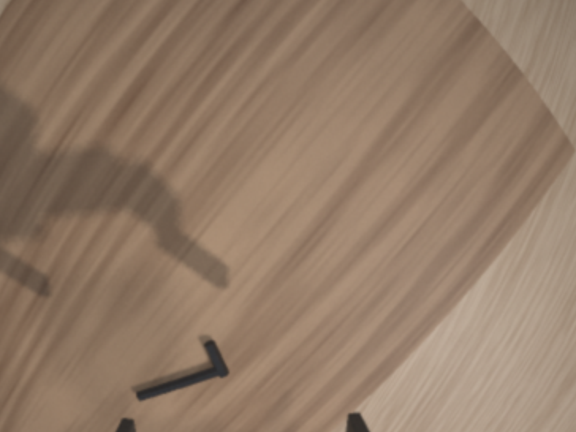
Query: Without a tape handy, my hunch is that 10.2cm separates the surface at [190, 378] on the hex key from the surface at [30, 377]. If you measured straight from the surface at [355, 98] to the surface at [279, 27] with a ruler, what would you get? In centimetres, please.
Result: 3.9
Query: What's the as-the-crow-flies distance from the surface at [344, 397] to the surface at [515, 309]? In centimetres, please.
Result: 9.7
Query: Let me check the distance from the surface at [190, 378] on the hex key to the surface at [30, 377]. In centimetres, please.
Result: 7.7
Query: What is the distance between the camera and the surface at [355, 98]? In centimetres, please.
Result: 16.2
